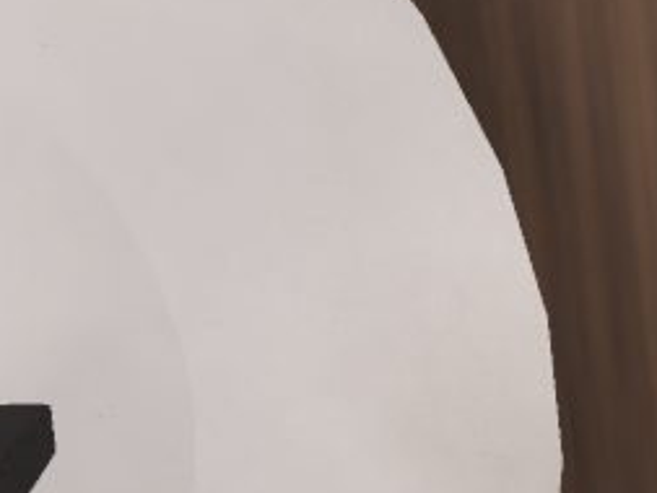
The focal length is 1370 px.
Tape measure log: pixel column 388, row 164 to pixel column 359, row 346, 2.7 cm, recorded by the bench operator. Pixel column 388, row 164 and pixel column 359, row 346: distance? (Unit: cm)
2.7 cm
